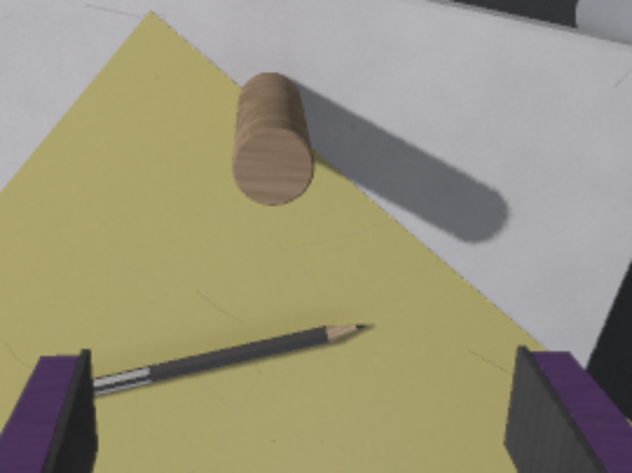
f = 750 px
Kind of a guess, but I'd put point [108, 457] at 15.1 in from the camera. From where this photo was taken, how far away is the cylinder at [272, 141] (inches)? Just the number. 8
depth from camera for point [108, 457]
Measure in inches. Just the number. 13.1
